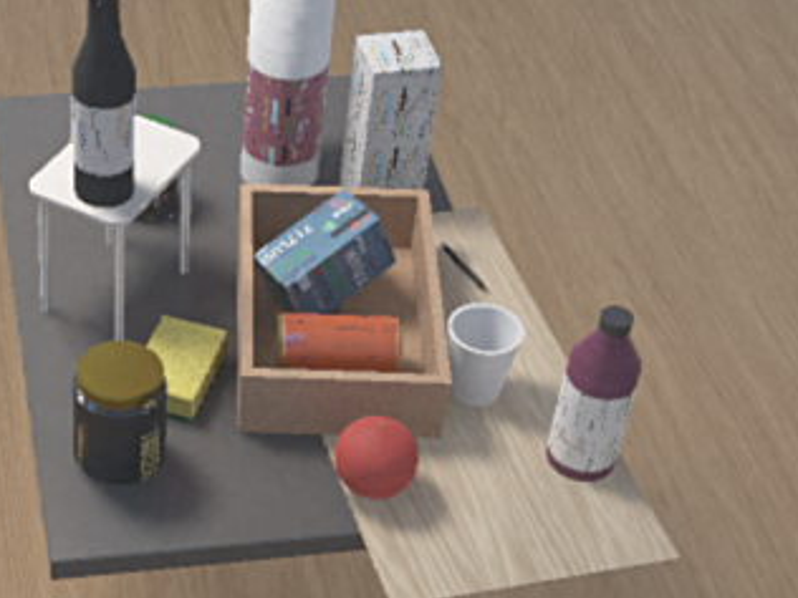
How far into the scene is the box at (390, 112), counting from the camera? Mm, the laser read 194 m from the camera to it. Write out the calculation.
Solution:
194 m can't be right, so I'll go by the picture.
Physical size: about 9.2 cm
Edge pixels: (348, 104), (434, 114)
Size in pixels = sqrt((434 - 348)^2 + (114 - 104)^2) = 87 px
Focal length: about 1820 px
Depth = focal length * physical size / size in pixels = 1820 * 9.2 / 87 = 192.5 cm
